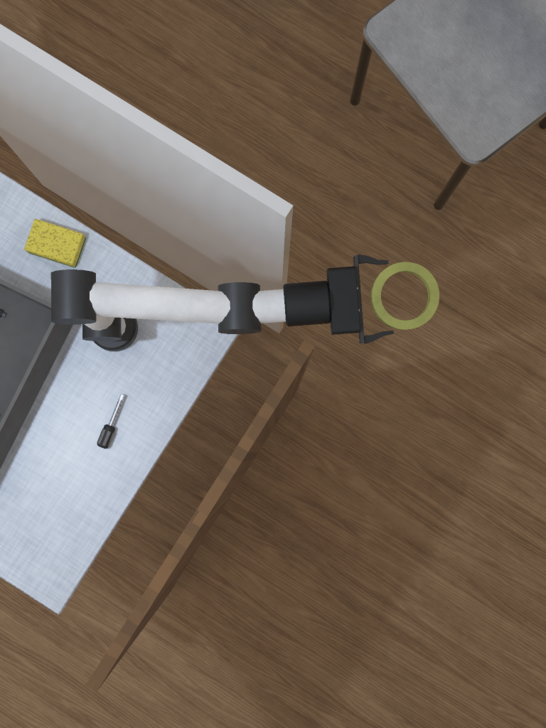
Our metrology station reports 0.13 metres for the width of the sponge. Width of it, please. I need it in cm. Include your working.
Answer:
Physical size ≈ 13.0 cm (your figure)
No estimate is needed, so the answer is 13.0 cm.
